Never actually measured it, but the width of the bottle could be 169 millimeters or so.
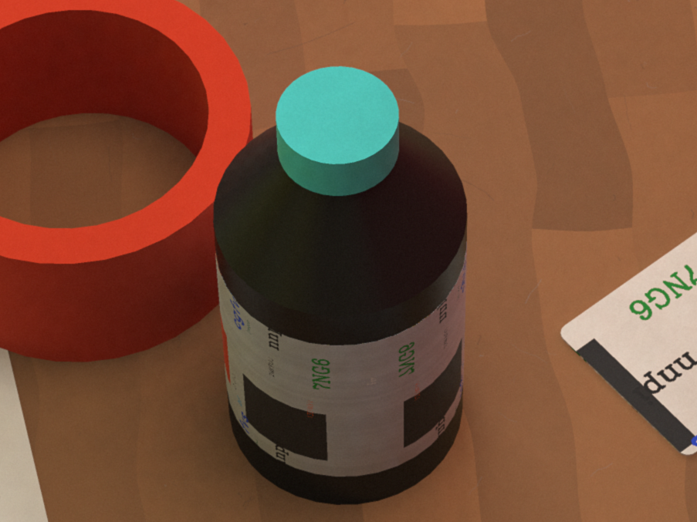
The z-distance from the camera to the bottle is 808 millimeters.
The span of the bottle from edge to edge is 63 millimeters.
